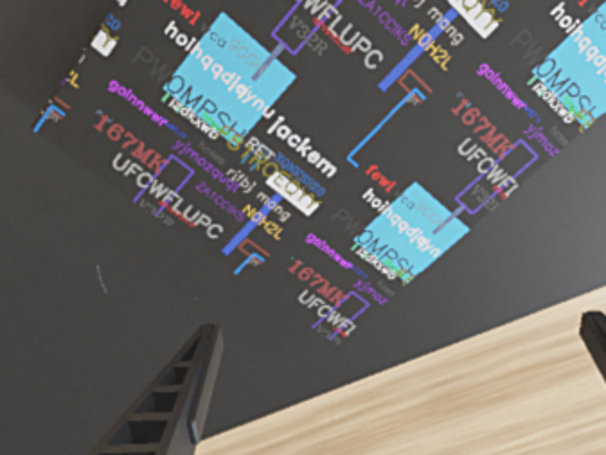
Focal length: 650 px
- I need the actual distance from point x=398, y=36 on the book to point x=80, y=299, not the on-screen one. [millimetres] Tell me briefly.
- Straight-line distance, point x=398, y=36 on the book to point x=80, y=299: 175 mm.
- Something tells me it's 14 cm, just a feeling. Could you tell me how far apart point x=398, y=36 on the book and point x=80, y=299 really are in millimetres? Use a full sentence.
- Taking depth into account, point x=398, y=36 on the book and point x=80, y=299 are 175 mm apart.
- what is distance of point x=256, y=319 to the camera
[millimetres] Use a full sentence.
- The range from the camera to point x=256, y=319 is 287 mm.
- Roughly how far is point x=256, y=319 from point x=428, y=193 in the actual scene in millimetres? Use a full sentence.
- The vector from point x=256, y=319 to point x=428, y=193 has a length of 100 mm.
